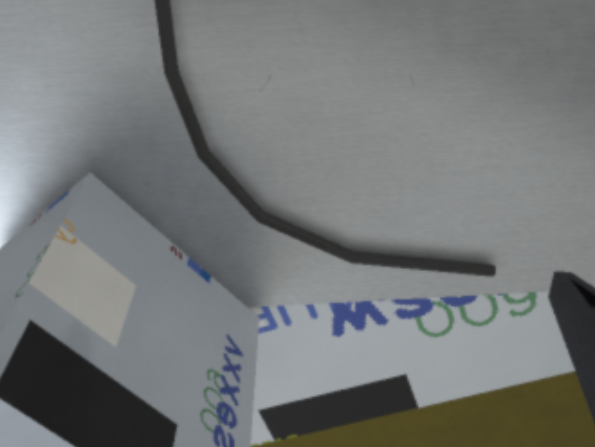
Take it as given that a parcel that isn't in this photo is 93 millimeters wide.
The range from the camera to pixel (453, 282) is 260 millimeters.
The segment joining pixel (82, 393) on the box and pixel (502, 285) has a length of 164 millimeters.
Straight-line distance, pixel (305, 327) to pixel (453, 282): 64 millimeters.
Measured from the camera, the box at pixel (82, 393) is 175 millimeters away.
